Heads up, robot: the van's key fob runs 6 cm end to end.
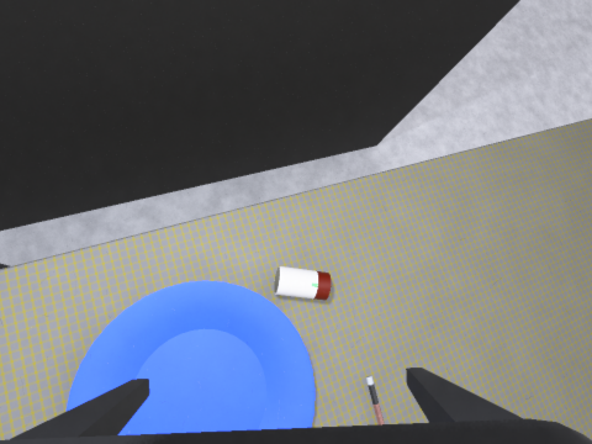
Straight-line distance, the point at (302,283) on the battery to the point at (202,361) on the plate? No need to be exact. About 14 cm
